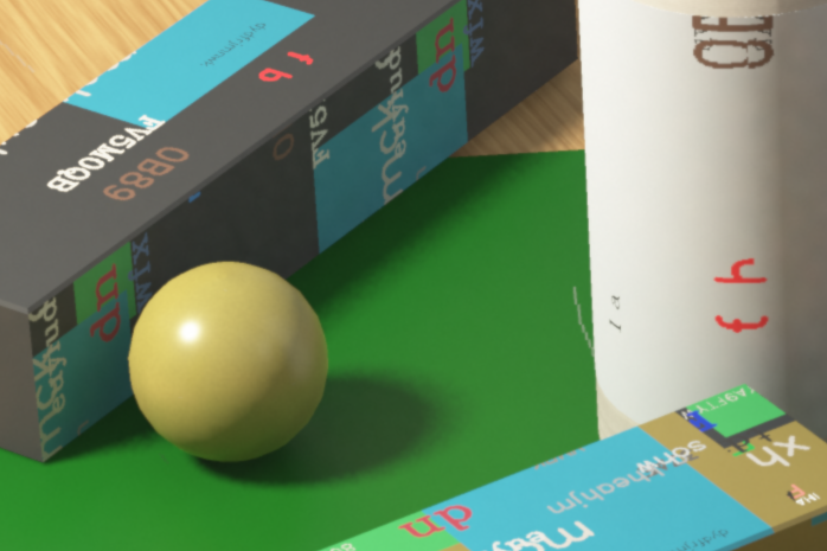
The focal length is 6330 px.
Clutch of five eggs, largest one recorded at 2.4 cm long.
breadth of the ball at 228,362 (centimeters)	4
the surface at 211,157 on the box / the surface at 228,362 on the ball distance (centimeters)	7
